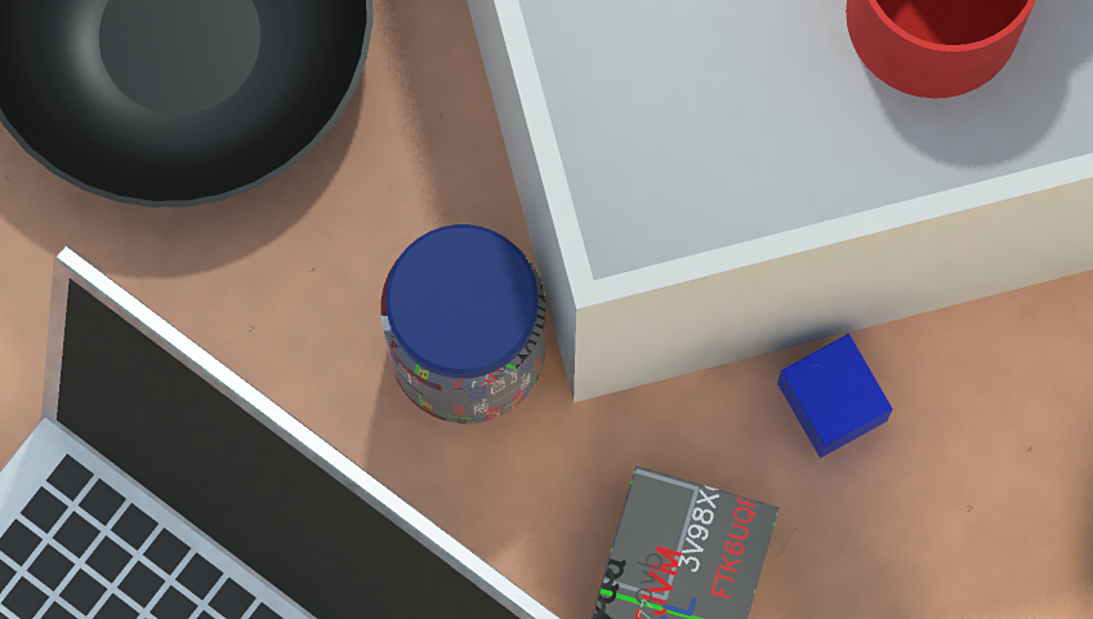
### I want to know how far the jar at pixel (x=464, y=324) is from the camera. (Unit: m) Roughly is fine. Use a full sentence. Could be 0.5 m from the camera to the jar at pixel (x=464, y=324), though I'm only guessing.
Relative to the camera, the jar at pixel (x=464, y=324) sits at a depth of 1.8 m.

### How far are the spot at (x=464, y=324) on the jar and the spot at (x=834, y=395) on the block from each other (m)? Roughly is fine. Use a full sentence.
Measured in 3D, the distance from the spot at (x=464, y=324) on the jar to the spot at (x=834, y=395) on the block is 0.2 m.

